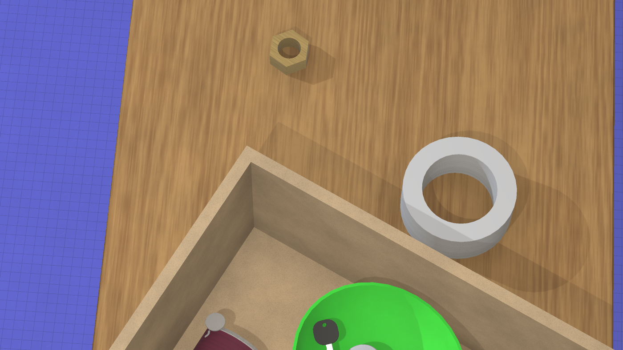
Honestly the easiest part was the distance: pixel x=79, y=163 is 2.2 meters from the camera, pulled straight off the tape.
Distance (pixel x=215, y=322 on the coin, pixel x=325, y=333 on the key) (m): 0.09
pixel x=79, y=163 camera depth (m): 2.2
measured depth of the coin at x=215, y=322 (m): 1.41
